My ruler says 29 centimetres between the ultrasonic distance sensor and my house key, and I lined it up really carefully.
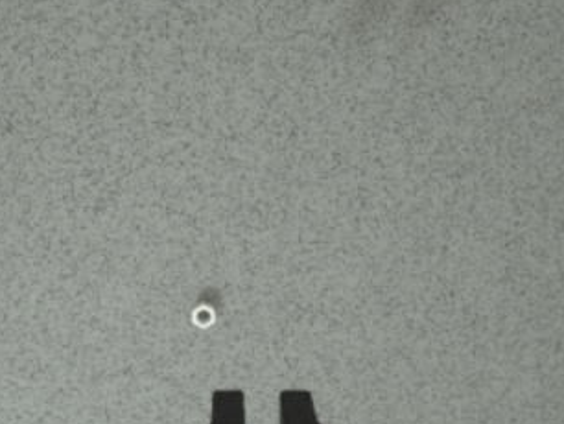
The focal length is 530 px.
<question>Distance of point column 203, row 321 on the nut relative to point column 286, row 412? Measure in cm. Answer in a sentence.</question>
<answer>The distance from point column 203, row 321 on the nut to point column 286, row 412 is 9.9 cm.</answer>
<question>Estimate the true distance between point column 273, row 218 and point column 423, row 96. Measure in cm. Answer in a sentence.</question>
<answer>Taking depth into account, point column 273, row 218 and point column 423, row 96 are 8.5 cm apart.</answer>
